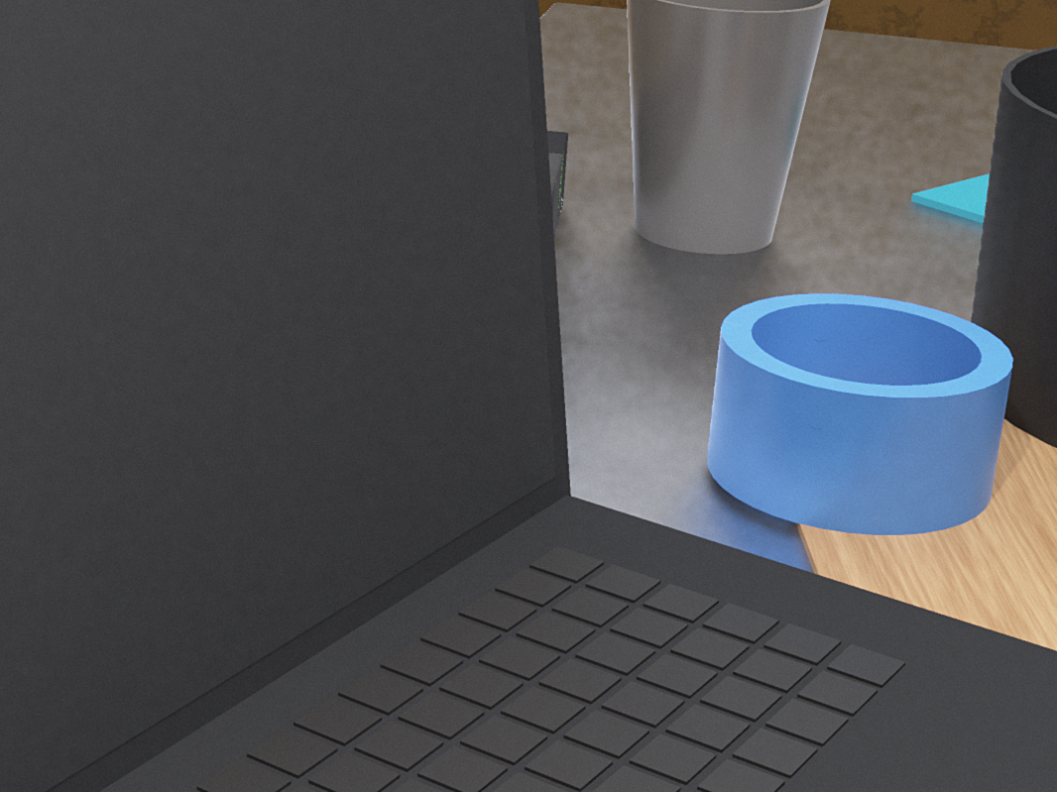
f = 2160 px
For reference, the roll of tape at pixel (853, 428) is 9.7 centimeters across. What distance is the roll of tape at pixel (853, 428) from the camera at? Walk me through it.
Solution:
Physical size = 9.7 cm, as given
Endpoints: (714, 396), (1000, 432)
Apparent size = √((1000 − 714)² + (432 − 396)²) = 288 px
Distance = focal length × physical size ÷ apparent size = 2160 × 9.7 ÷ 288 = 72.8 cm
